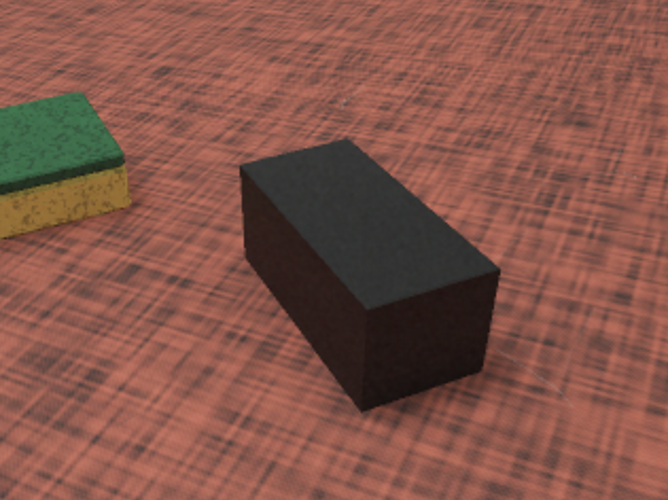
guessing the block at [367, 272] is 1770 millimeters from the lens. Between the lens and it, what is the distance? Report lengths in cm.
23.6 centimeters
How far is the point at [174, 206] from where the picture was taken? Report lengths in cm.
34.5 centimeters
